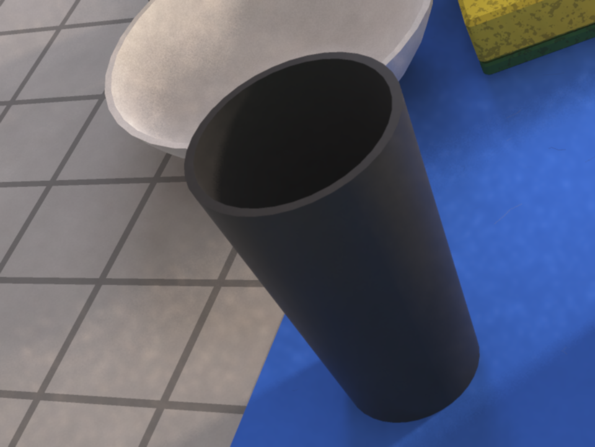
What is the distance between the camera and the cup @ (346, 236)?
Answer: Around 375mm.
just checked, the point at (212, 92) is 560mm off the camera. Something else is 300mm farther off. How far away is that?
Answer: 860mm.
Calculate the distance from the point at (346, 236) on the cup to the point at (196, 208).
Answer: Around 181mm.
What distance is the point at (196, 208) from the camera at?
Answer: Around 521mm.
